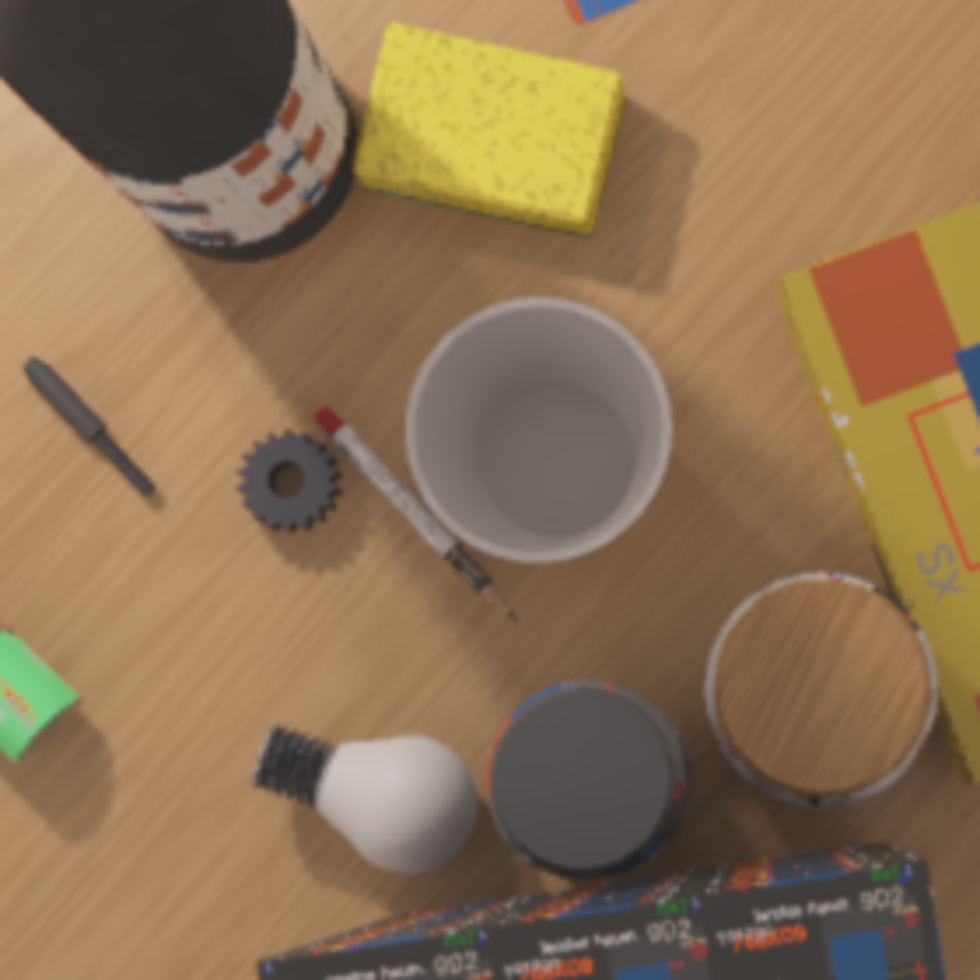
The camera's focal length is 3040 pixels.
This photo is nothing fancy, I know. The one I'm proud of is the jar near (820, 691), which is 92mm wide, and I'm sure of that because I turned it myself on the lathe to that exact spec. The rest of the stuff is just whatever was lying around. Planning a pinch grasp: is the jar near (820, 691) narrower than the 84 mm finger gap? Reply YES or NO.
NO
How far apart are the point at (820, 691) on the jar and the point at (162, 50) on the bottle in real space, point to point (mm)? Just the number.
366
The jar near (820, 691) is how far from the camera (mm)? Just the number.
1230
